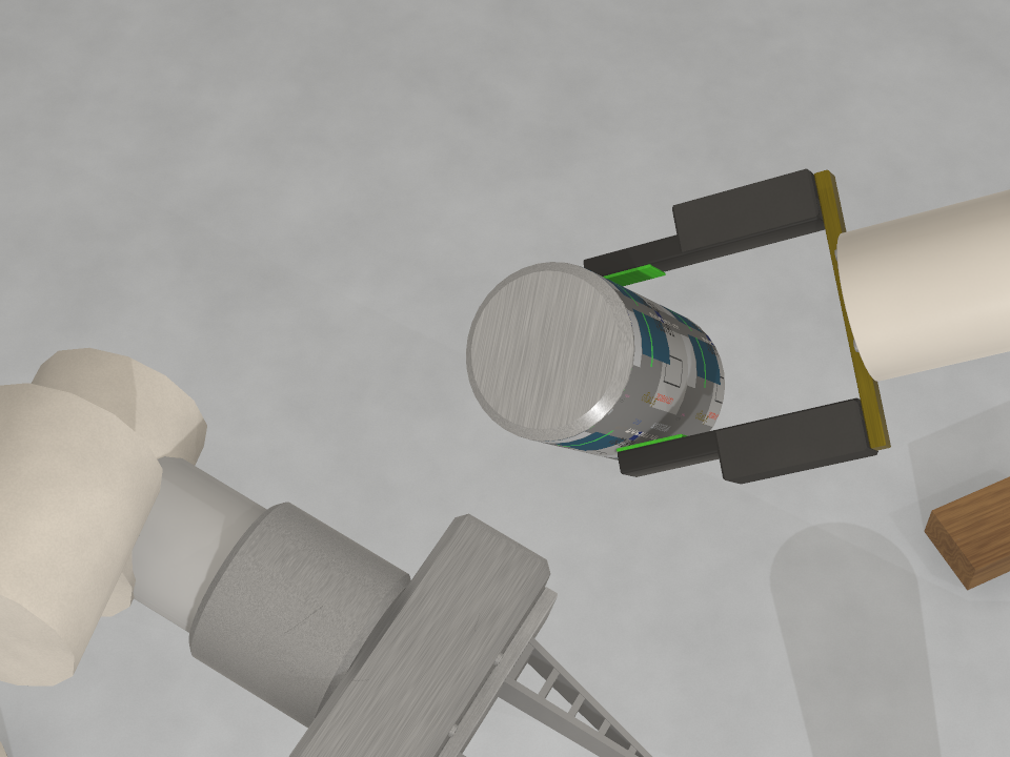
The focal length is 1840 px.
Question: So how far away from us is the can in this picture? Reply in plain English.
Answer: Close to 0.661 metres.

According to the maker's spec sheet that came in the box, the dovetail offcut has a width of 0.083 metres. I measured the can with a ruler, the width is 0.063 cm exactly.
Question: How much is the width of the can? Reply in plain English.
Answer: About 0.063 metres, going by the photo. Is 0.063 cm a typo?

